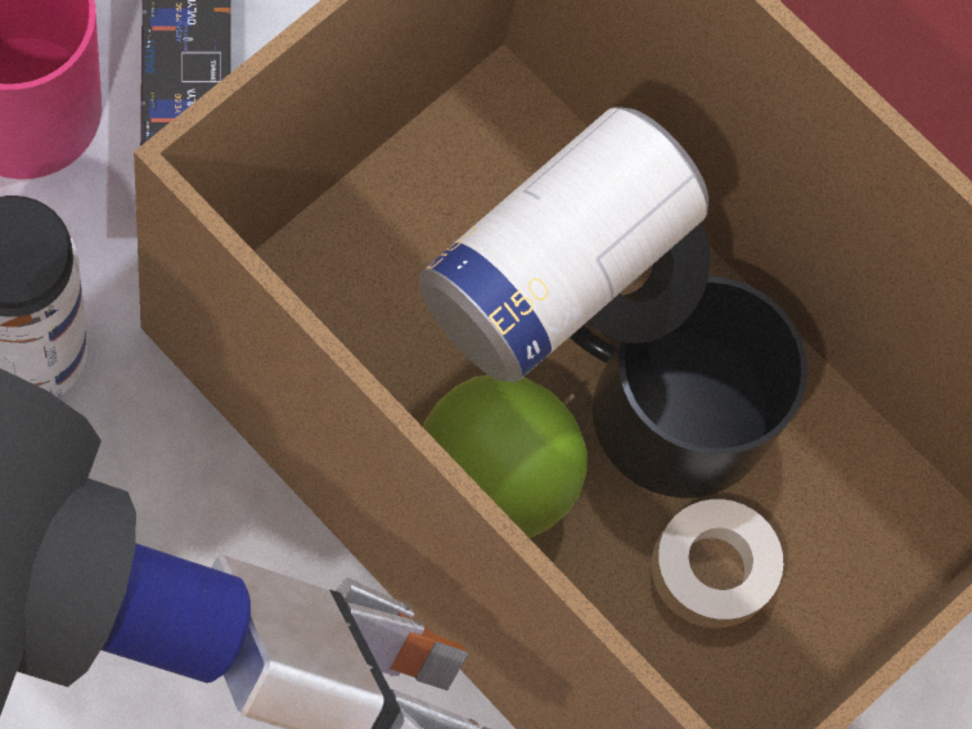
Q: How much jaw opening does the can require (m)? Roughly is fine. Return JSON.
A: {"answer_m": 0.06}
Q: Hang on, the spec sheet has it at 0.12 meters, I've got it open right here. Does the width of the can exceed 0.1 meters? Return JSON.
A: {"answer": true}
